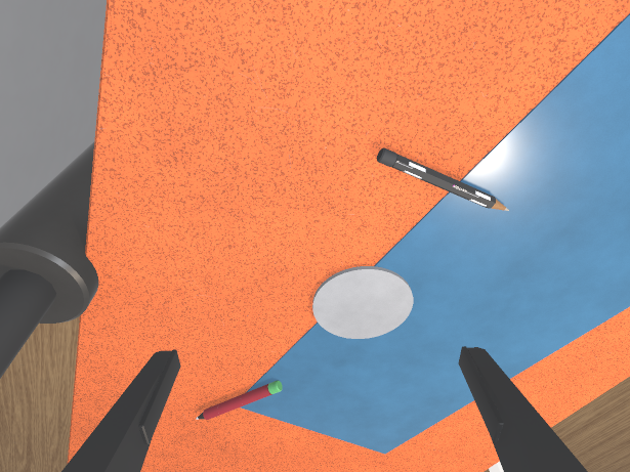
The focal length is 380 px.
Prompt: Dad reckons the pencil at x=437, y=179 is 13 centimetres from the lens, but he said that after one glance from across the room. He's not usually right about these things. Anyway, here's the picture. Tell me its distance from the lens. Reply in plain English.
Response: Its depth is about 26.9 centimetres.

